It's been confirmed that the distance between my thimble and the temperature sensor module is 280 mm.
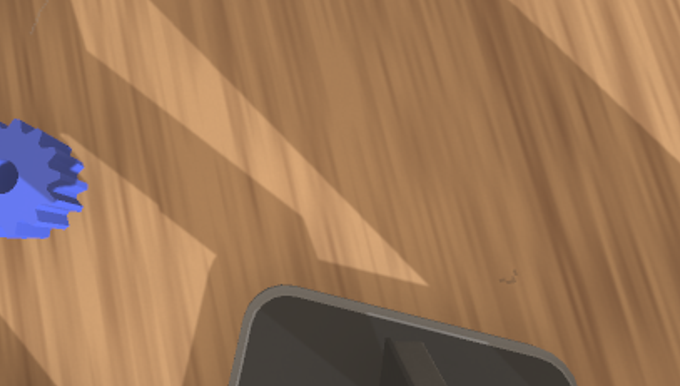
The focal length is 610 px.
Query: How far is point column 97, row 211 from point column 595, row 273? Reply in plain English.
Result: A string stretched from point column 97, row 211 to point column 595, row 273 would measure 114 mm.
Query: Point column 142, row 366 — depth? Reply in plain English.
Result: The range from the camera to point column 142, row 366 is 137 mm.
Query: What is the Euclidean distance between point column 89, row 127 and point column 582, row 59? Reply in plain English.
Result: The distance from point column 89, row 127 to point column 582, row 59 is 120 mm.
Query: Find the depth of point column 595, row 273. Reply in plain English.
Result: In camera coordinates, point column 595, row 273 has a depth of 155 mm.
